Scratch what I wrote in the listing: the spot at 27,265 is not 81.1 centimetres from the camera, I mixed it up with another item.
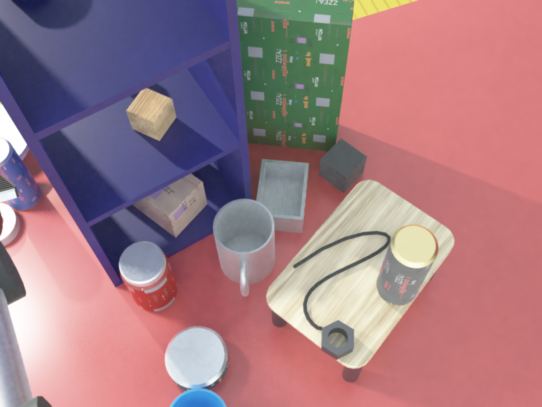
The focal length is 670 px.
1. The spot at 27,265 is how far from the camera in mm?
1001 mm.
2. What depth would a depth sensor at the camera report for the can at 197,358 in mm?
897 mm.
